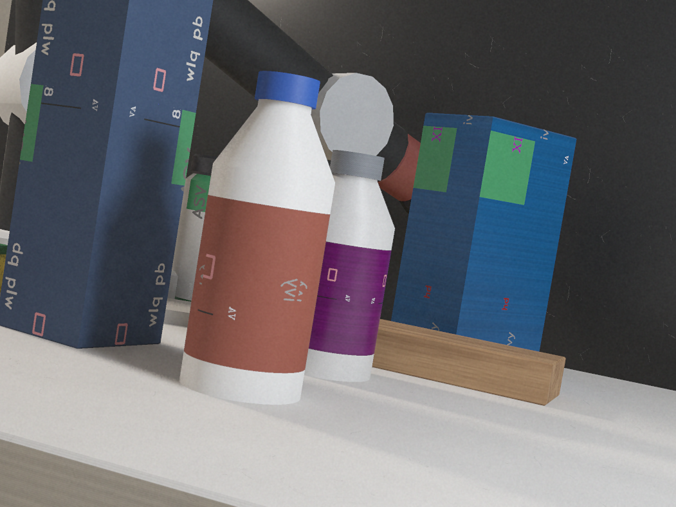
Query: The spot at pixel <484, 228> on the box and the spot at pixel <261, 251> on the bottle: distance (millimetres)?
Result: 250 mm
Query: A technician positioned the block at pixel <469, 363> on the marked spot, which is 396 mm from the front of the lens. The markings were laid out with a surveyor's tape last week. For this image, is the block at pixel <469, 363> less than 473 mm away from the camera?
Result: Yes
